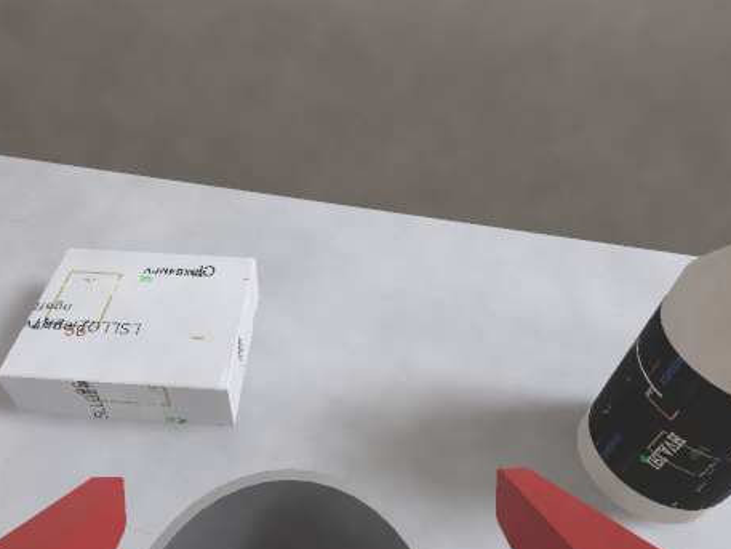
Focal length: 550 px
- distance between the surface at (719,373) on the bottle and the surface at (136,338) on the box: 22.5 centimeters.
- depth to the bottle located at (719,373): 18.4 centimeters.
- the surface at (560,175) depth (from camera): 61.1 centimeters.
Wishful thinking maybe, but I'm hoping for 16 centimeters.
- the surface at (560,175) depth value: 61.1 centimeters.
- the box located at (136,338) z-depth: 24.6 centimeters.
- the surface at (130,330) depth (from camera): 24.9 centimeters.
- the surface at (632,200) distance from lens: 62.1 centimeters.
